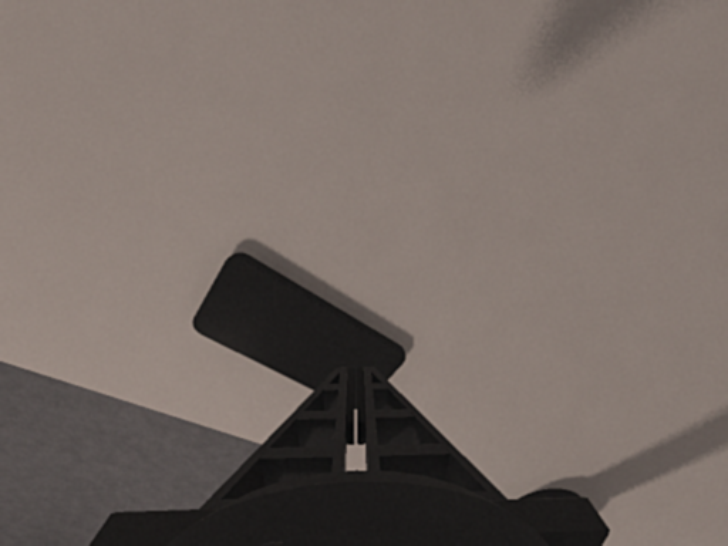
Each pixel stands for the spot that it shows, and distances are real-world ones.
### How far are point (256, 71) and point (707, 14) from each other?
23.2 centimetres

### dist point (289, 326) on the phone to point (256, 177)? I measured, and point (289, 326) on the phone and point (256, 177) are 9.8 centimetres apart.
9.8 centimetres

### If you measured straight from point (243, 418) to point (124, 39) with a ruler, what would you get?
25.7 centimetres

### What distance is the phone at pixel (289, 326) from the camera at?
18.7 centimetres

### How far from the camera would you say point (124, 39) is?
13.4 centimetres

